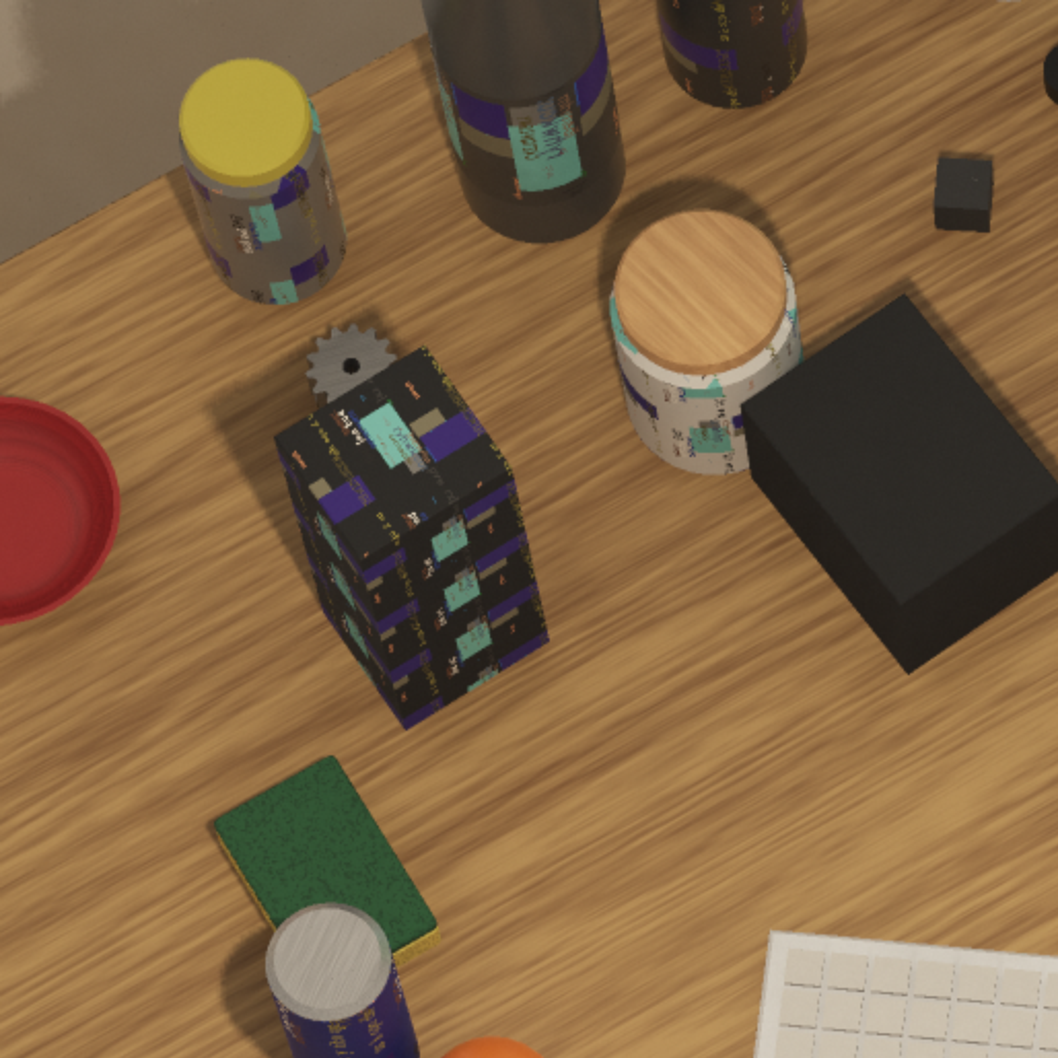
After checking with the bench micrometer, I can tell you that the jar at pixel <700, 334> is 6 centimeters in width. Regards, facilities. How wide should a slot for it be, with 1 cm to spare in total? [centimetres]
7 cm

